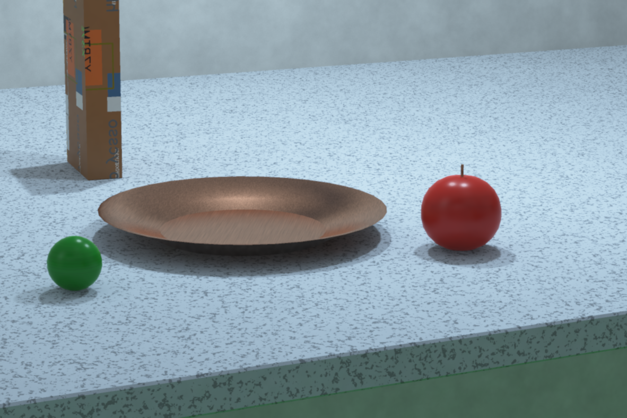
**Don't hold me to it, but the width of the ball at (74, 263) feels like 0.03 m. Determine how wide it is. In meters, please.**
Approximately 0.04 m.

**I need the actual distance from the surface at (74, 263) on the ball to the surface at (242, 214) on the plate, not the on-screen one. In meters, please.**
About 0.28 m.

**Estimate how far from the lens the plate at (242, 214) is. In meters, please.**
Estimated at 1.68 m.

